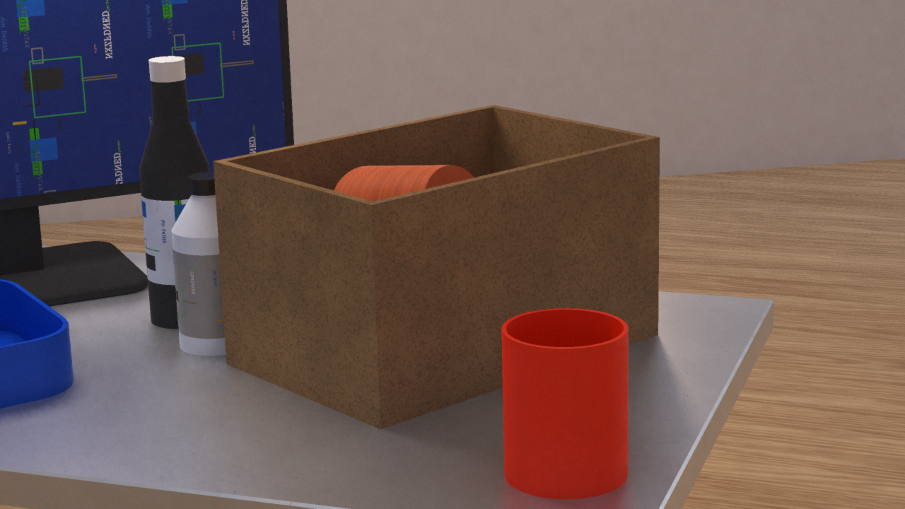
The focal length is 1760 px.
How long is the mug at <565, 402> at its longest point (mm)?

134 mm

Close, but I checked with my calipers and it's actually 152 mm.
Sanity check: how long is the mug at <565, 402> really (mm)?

152 mm

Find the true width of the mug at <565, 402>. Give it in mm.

94 mm

